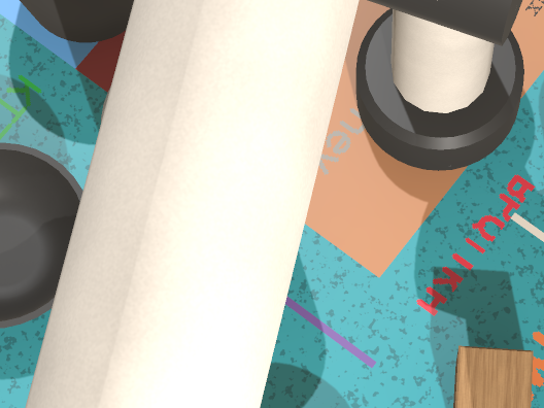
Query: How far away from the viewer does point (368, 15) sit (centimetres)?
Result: 96 cm from the camera.
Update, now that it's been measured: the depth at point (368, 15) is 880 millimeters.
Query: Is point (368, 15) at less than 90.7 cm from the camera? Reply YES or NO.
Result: YES
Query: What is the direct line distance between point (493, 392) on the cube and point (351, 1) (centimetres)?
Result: I get 44.3 cm.
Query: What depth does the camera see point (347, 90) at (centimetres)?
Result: 87 cm.
